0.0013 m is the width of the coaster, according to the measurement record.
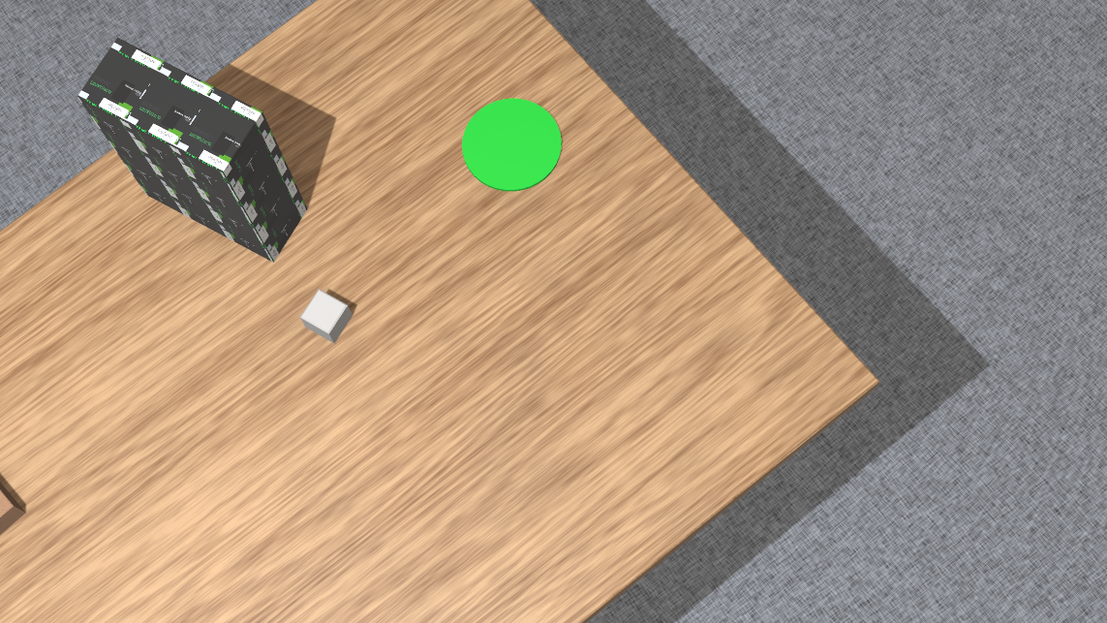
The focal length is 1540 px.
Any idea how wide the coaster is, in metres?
That 0.0013 m doesn't fit this picture. I'd estimate 0.1 m.

